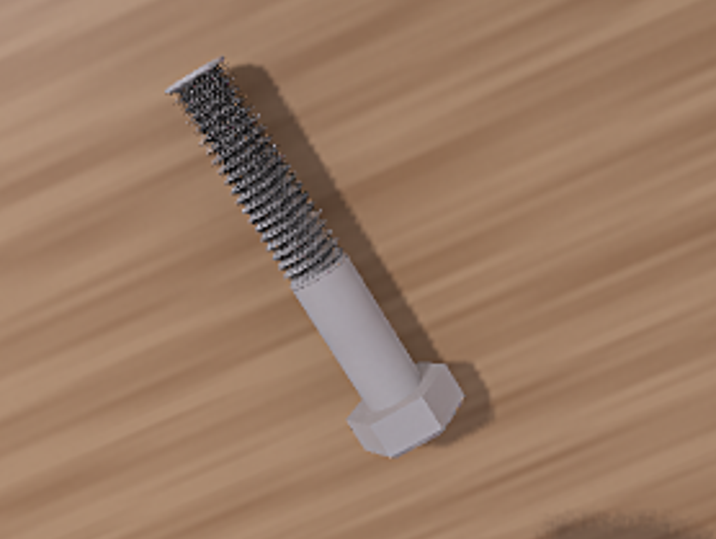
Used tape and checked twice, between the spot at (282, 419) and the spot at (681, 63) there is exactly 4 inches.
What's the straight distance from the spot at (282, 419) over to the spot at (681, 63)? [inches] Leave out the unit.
4
